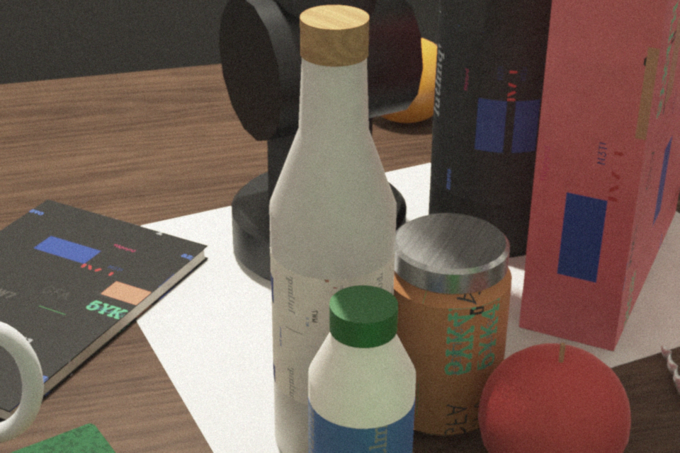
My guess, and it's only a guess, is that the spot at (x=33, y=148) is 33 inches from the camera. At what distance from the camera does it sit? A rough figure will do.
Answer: 36 inches.
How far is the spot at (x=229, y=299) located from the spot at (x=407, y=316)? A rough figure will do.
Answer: 7 inches.
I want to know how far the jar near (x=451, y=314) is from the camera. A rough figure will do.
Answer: 23 inches.
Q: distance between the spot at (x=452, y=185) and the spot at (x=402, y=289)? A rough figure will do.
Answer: 8 inches.
